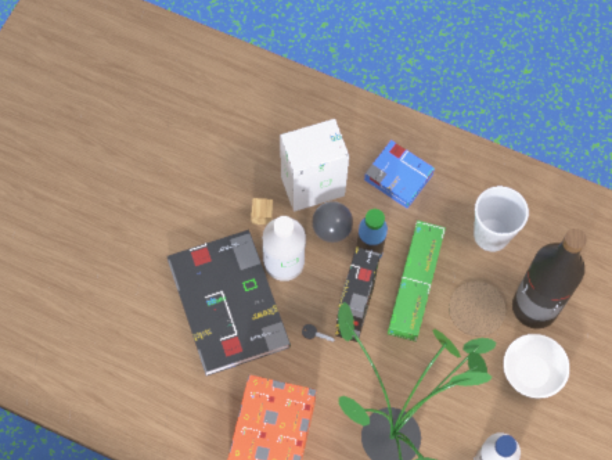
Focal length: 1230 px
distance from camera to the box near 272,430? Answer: 1.81 metres.
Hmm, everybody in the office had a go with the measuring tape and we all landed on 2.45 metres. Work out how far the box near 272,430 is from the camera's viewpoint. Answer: 2.45 metres.
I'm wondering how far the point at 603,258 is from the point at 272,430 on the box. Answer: 0.84 metres.
